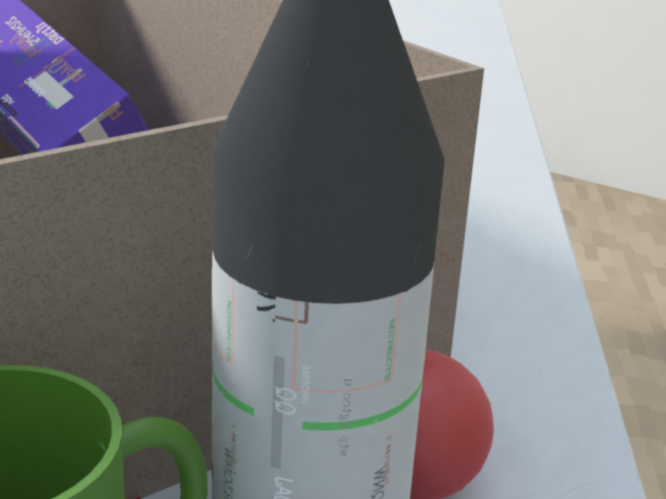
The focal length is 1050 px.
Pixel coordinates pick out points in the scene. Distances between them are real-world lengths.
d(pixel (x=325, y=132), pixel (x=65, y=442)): 5.7 inches
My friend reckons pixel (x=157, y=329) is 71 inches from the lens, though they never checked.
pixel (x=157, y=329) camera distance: 17.2 inches
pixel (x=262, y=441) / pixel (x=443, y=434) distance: 4.4 inches
